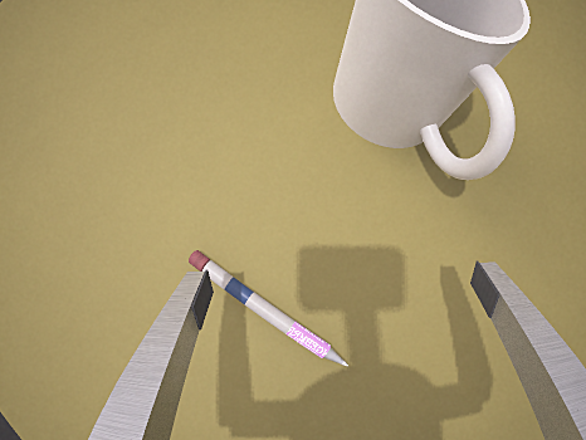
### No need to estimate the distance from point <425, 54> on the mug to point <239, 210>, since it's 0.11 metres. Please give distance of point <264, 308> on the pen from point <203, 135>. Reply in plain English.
It comes to 0.096 metres.

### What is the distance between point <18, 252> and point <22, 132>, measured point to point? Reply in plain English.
Straight line: 0.08 metres.

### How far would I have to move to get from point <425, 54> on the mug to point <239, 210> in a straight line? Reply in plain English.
I'll go with the given 0.11 metres.

